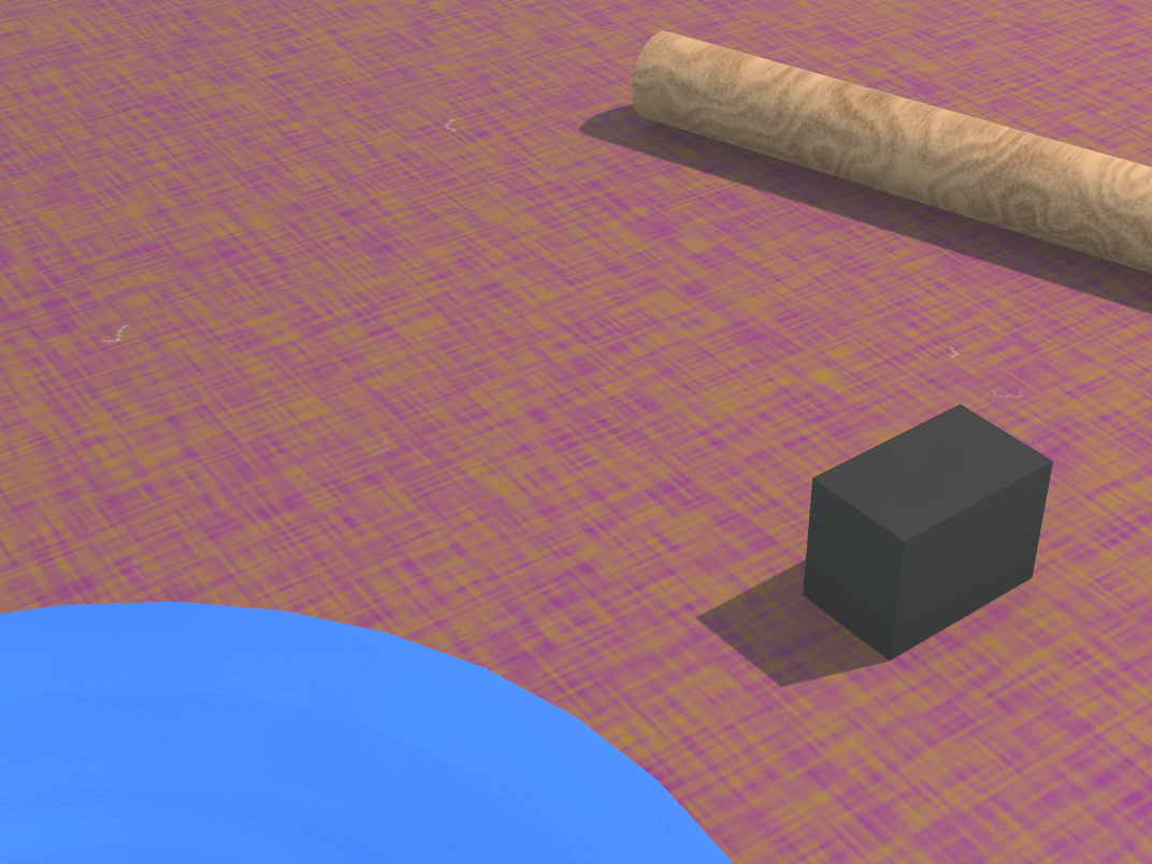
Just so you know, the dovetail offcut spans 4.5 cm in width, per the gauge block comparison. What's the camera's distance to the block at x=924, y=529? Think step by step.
Actual size ≈ 3.7 cm
Endpoints: (879, 445), (975, 610)
Size in pixels = √((975 - 879)² + (610 - 445)²) = 191 px
Focal length ≈ 1850 px
Distance from the camera = focal length × actual size / size in pixels = 1850 × 3.7 / 191 = 35.8 cm
